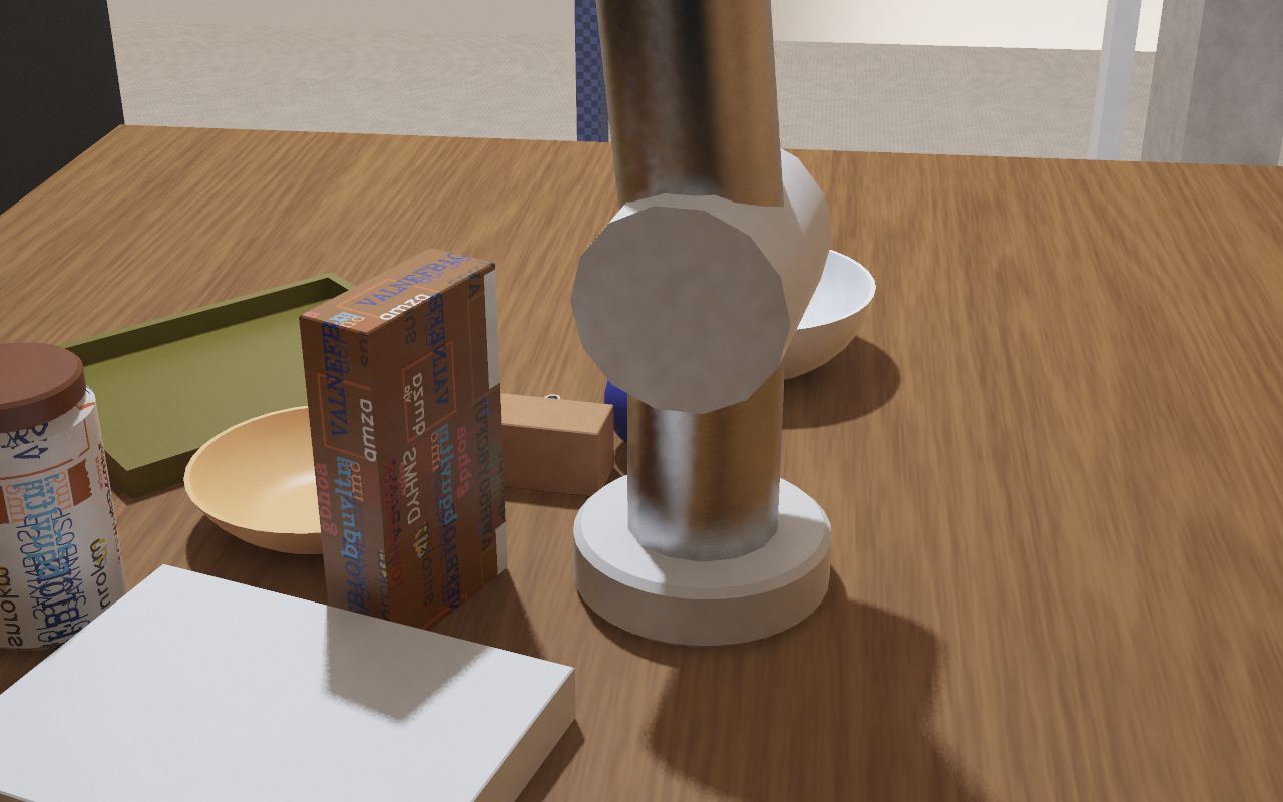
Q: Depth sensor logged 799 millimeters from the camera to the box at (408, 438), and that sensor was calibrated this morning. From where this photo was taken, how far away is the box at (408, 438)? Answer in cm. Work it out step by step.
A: Distance from the camera = 79.9 cm (your figure)
No estimate is needed, so the answer is 79.9 cm.
